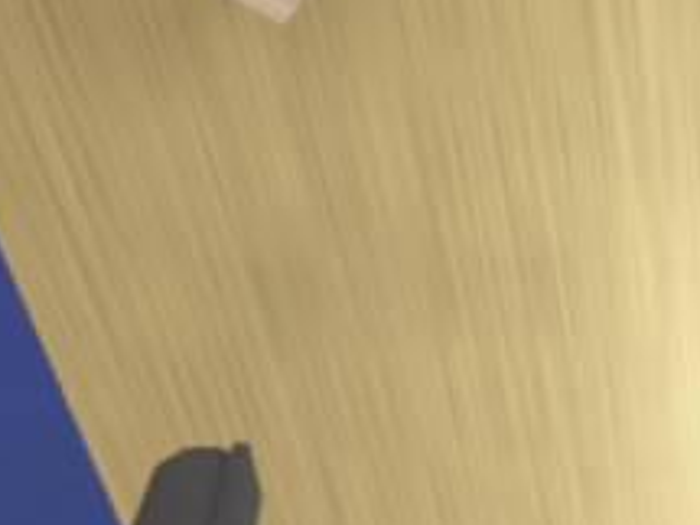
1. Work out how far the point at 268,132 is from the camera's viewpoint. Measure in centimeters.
37.8 cm
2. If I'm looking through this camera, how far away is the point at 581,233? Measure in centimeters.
38.3 cm
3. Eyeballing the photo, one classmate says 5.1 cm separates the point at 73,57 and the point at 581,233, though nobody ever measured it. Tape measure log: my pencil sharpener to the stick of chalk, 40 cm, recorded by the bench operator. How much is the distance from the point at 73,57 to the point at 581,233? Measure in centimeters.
12 cm
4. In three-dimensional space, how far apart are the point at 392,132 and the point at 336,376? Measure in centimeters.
8.3 cm
